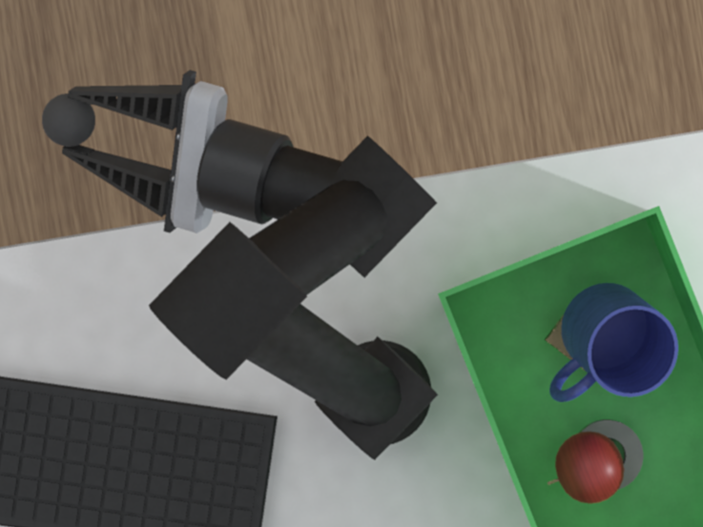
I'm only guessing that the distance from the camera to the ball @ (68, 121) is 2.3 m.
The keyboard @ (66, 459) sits 2.3 m from the camera.
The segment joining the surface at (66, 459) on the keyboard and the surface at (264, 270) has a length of 0.7 m.
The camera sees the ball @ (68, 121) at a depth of 1.9 m.
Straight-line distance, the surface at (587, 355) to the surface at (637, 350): 0.1 m.
